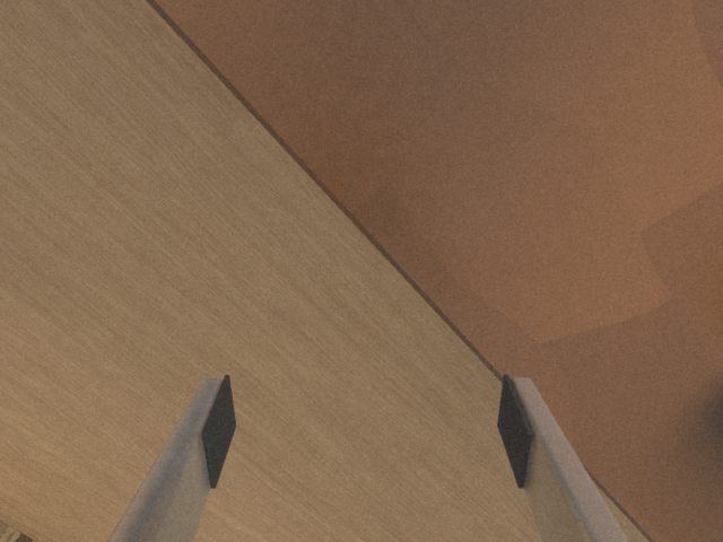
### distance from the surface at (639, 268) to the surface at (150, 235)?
Around 102 cm.

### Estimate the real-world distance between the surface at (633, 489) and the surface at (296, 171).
Around 88 cm.

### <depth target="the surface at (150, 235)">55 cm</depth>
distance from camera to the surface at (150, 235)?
55 cm.

